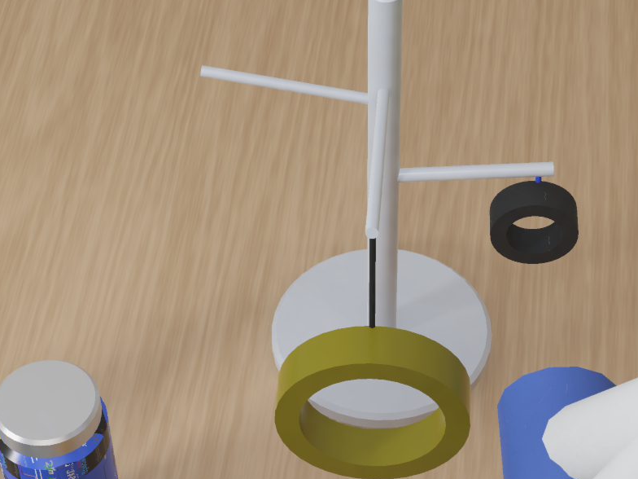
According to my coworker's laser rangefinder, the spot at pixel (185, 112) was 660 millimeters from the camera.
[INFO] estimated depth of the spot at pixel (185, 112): 660 millimeters
